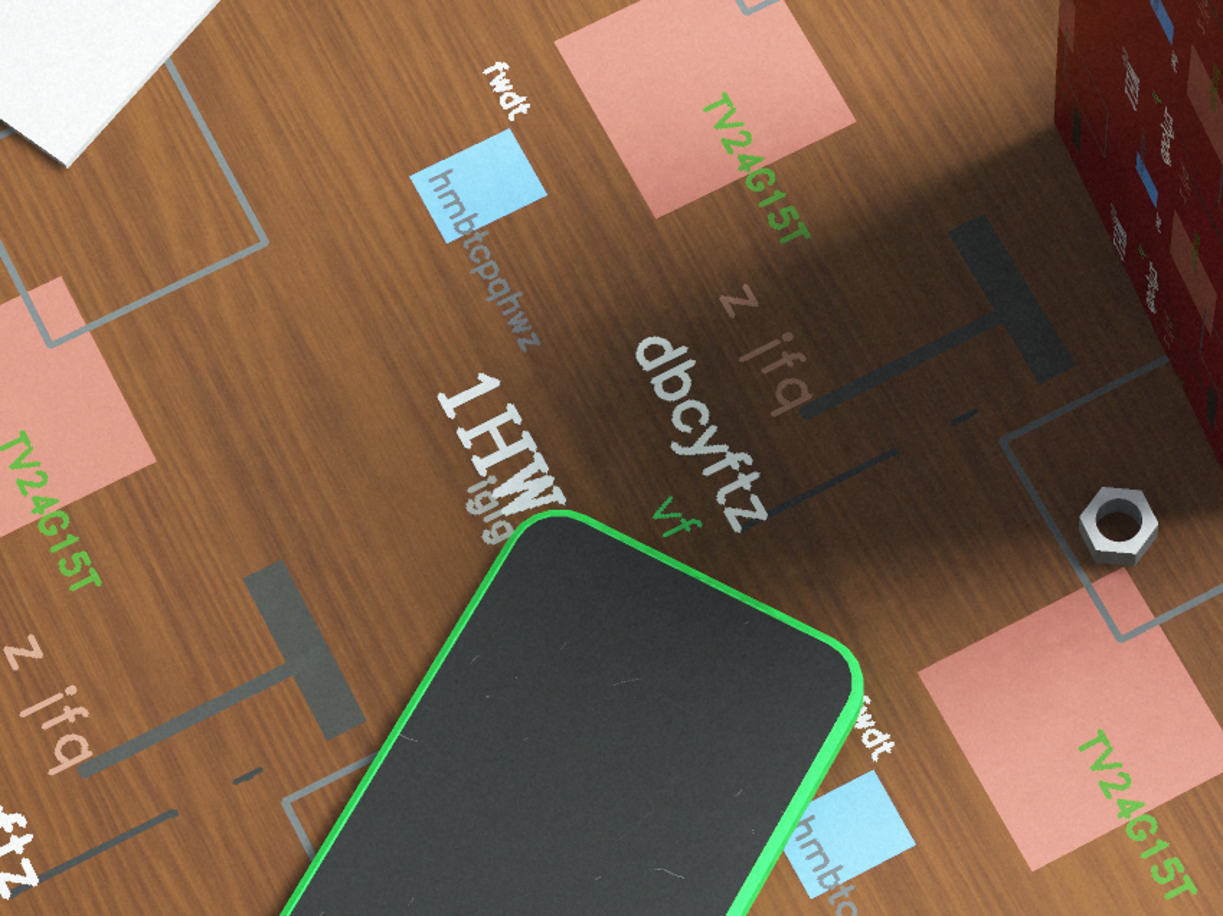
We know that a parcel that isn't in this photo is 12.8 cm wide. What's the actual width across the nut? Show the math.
Depth ~ 83.4 cm
Opposite edges: (1079, 523), (1158, 530)
Span in pixels = sqrt((1158 - 1079)**2 + (530 - 523)**2) = 79 px
Focal length ~ 4470 px
Physical span = depth * span in pixels / focal length = 83.4 * 79 / 4470 = 1.5 cm
